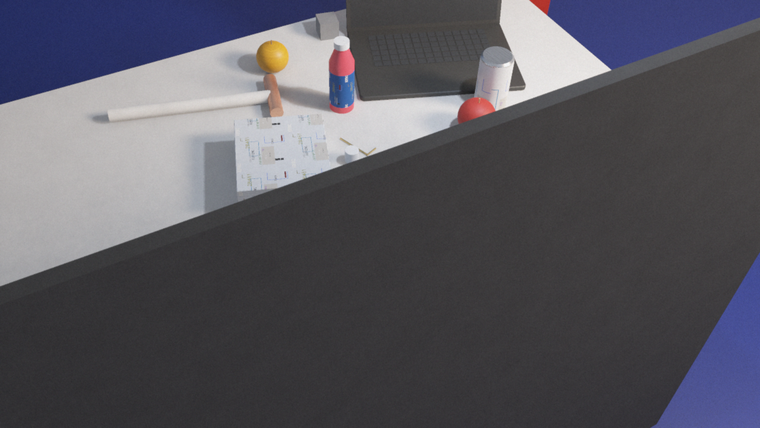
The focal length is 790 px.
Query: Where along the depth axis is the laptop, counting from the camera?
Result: 1.74 metres.
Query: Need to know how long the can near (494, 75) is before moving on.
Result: Around 0.11 metres, longest side.
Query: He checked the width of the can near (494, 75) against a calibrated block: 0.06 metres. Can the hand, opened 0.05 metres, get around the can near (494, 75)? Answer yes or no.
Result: no
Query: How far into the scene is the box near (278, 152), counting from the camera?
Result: The camera is 1.35 metres from the box near (278, 152).
